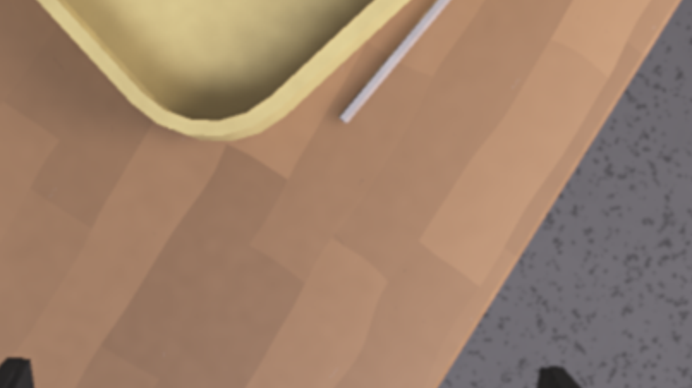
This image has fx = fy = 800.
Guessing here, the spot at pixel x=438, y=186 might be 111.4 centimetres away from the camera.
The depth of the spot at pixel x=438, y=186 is 38.4 centimetres.
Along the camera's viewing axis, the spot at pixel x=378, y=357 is 38.3 centimetres out.
